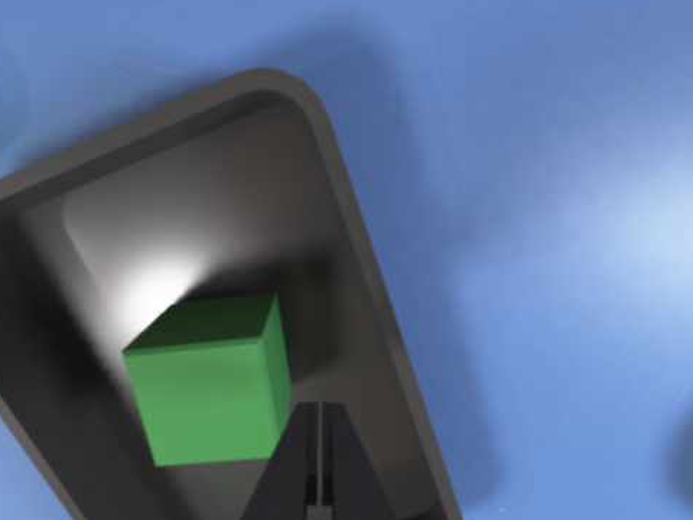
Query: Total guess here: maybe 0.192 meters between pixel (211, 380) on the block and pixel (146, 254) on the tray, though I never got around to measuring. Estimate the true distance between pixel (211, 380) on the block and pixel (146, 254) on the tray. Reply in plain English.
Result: The 3D distance between pixel (211, 380) on the block and pixel (146, 254) on the tray comes to 0.066 meters.
